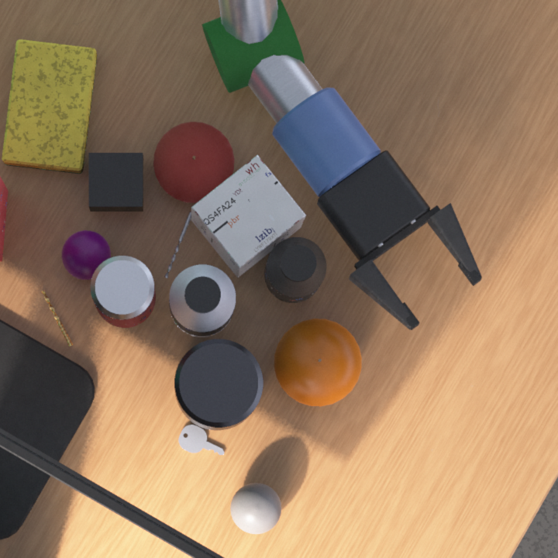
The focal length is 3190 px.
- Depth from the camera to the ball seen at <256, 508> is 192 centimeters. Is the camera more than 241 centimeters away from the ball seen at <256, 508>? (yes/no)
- No
